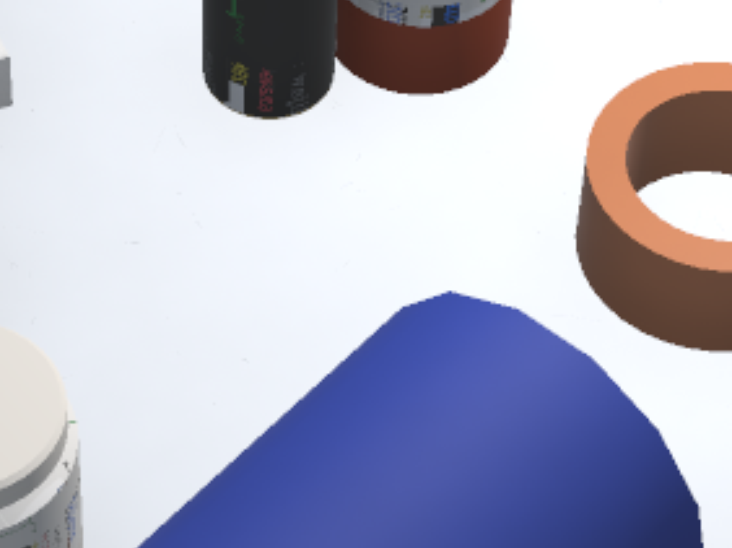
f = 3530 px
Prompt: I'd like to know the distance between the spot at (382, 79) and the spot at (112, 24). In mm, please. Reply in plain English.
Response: Between the spot at (382, 79) and the spot at (112, 24), the distance is 115 mm.

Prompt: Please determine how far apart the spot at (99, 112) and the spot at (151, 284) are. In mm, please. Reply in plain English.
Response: The distance from the spot at (99, 112) to the spot at (151, 284) is 91 mm.

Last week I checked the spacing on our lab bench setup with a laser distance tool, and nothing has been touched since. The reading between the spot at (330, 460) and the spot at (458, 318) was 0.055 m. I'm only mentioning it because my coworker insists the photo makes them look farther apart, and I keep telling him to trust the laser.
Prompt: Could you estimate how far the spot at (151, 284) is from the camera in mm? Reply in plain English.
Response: The camera depth at the spot at (151, 284) is 1372 mm.

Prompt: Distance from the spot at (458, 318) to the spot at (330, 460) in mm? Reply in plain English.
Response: Taking depth into account, the spot at (330, 460) and the spot at (458, 318) are 55 mm apart.

